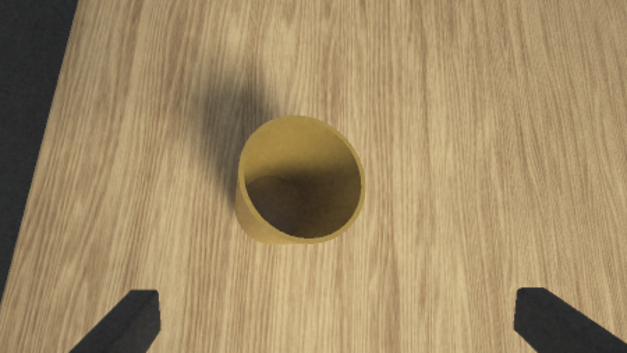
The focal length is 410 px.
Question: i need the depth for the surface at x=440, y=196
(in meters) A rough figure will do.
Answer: 0.36

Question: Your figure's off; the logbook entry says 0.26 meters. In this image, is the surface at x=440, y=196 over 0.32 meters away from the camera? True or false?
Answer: false

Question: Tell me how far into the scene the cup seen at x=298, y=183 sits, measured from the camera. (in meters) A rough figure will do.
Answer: 0.22

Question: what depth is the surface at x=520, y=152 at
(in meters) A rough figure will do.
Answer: 0.3

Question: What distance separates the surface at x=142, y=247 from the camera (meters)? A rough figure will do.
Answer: 0.19

